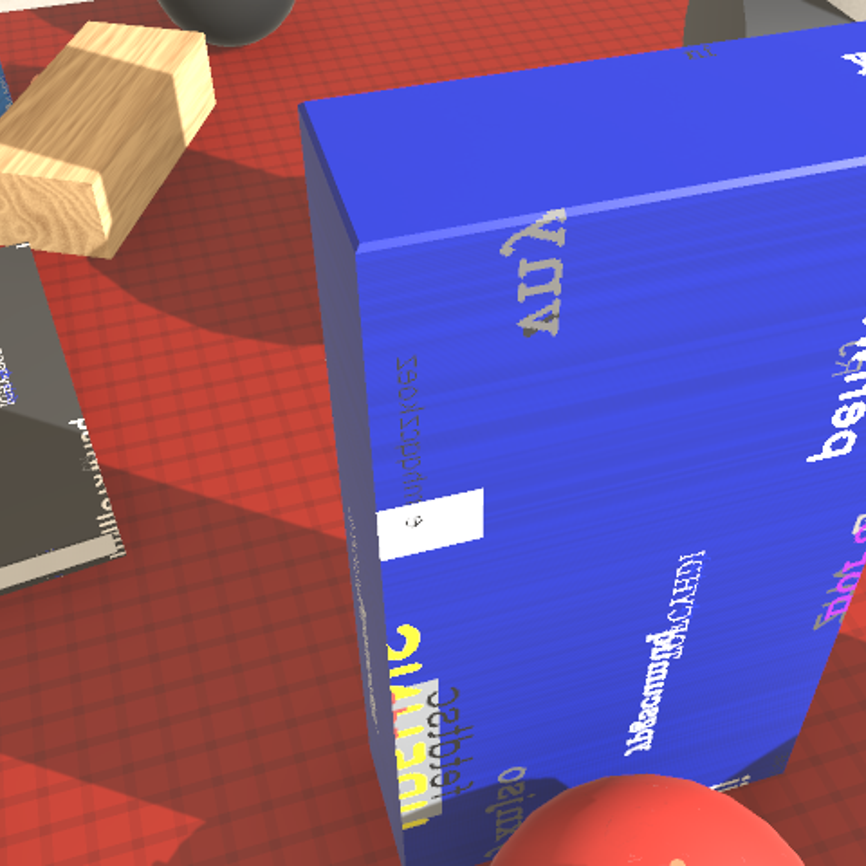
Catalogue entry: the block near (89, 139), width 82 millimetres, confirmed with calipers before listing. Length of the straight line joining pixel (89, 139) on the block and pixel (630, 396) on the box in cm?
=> 44 centimeters.
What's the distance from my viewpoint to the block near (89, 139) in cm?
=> 58.8 centimeters.
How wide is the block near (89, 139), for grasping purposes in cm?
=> 8.2 centimeters.
